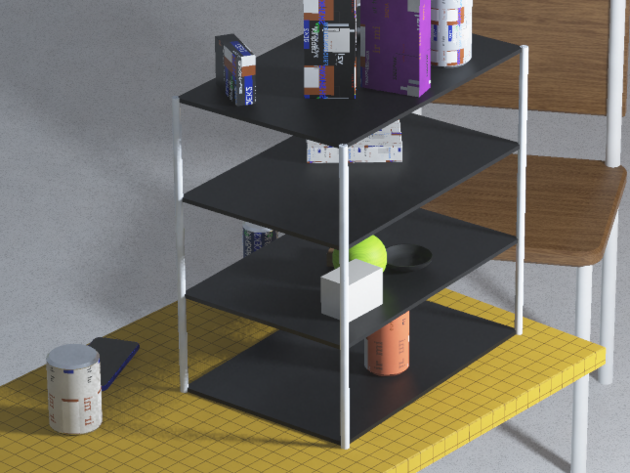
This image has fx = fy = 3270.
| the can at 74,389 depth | 4.51 m |
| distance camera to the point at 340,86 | 4.45 m |
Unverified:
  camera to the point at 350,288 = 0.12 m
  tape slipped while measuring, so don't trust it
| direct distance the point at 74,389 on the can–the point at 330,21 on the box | 0.62 m |
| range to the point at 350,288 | 4.49 m |
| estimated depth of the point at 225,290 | 4.6 m |
